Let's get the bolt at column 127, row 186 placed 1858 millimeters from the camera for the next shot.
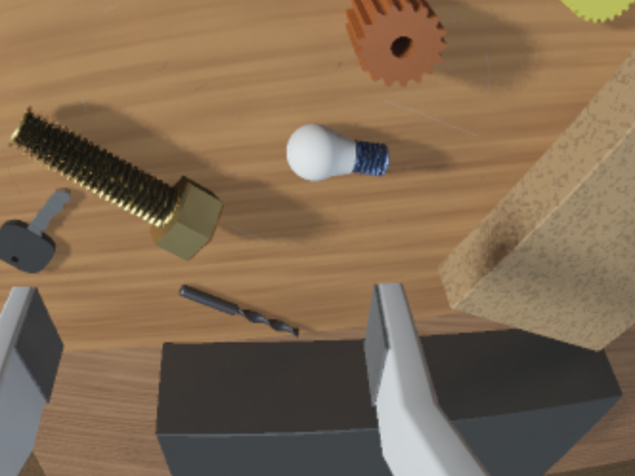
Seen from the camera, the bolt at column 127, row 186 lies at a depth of 180 millimeters.
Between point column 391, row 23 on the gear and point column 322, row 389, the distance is 179 millimeters.
